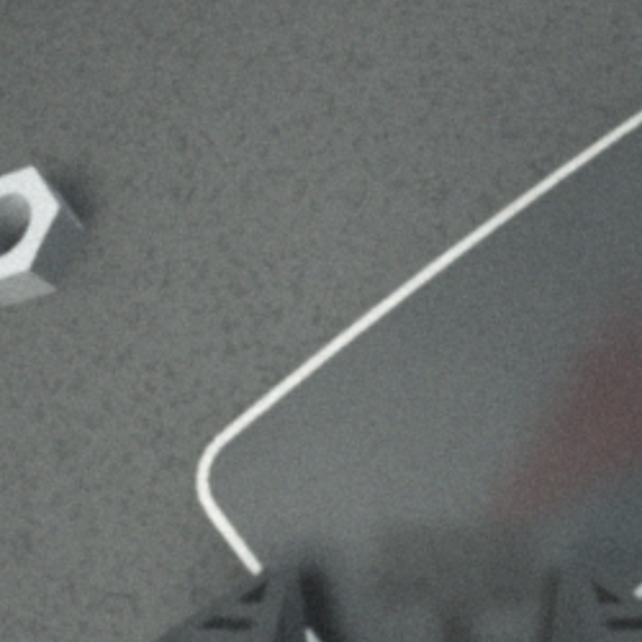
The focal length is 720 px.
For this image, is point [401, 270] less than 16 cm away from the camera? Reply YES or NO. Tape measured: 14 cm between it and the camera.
YES
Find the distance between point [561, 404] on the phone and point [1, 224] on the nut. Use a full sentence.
The direct distance between point [561, 404] on the phone and point [1, 224] on the nut works out to 13 cm.
